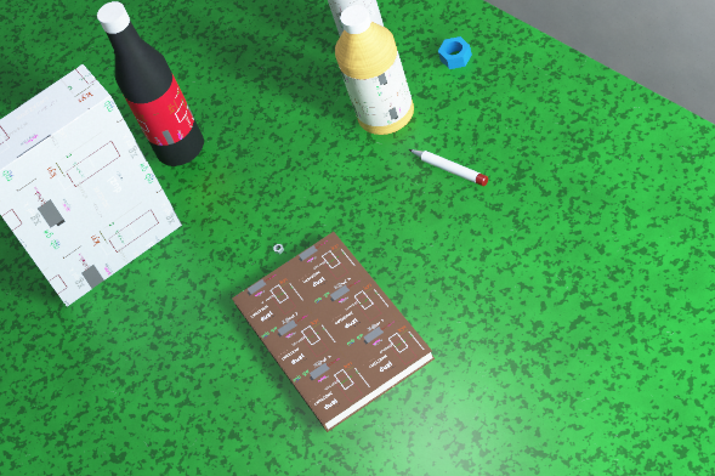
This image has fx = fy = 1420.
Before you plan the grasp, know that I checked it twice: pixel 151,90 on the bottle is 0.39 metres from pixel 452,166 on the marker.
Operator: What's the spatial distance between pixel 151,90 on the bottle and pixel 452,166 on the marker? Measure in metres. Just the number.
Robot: 0.39
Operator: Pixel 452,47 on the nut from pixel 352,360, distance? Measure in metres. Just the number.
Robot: 0.49
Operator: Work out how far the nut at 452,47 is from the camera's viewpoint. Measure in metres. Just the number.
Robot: 1.89
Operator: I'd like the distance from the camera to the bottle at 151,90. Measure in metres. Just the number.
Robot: 1.77
